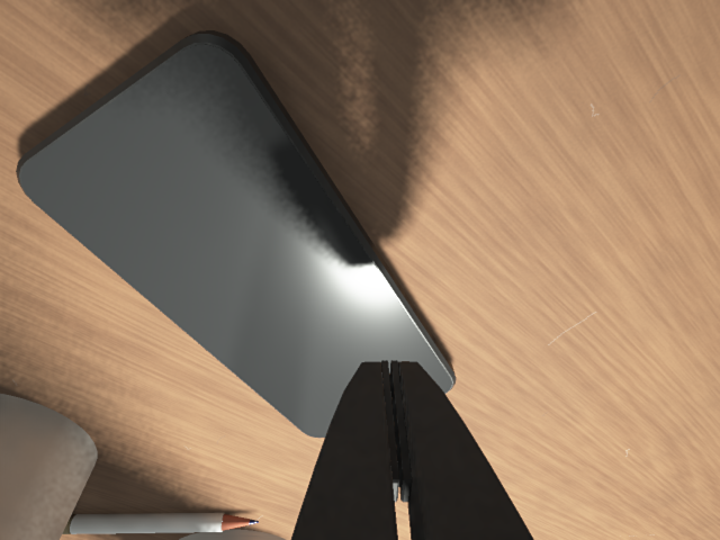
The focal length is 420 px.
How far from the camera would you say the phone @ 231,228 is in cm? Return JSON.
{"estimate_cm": 12.4}

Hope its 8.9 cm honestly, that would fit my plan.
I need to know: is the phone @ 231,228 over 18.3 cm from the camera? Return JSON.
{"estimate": false}

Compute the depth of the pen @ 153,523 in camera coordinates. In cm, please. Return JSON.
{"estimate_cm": 23.7}

